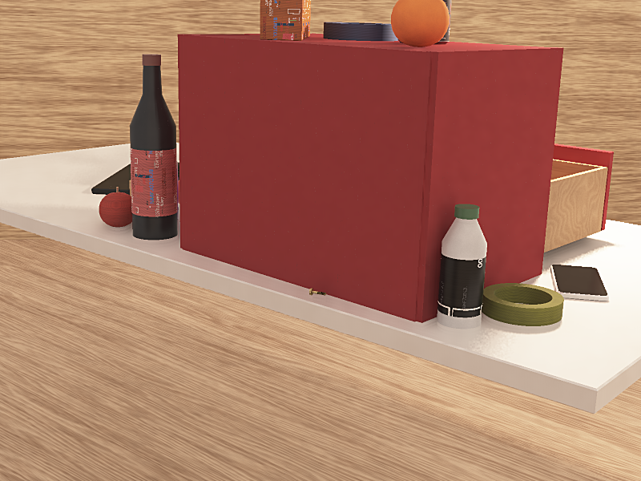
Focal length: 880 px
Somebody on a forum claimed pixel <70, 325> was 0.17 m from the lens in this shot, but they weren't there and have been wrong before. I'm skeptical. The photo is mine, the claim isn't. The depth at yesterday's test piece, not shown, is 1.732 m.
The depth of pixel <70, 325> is 2.863 m.
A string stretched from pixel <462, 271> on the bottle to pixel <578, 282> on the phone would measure 0.28 m.
